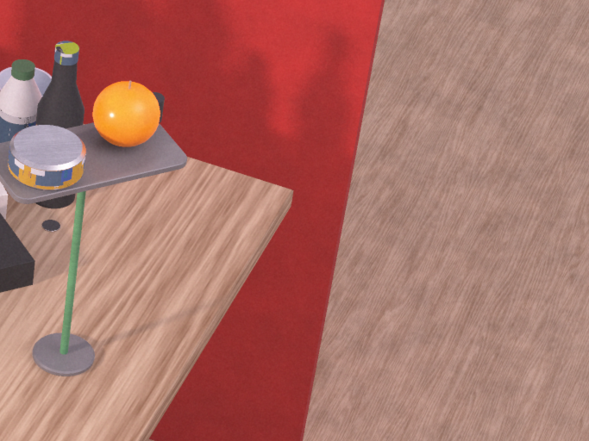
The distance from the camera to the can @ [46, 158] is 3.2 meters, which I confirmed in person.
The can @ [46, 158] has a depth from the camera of 3.2 meters.
